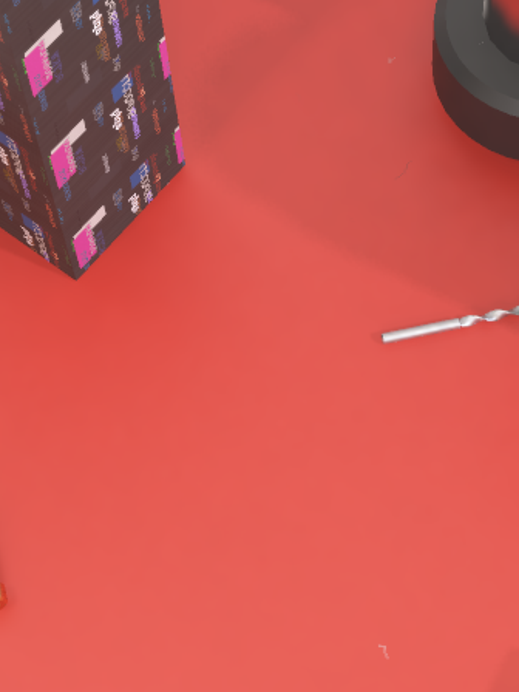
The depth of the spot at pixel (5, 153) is 645 mm.
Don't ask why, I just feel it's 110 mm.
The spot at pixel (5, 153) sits 645 mm from the camera.
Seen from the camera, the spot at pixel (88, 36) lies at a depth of 606 mm.
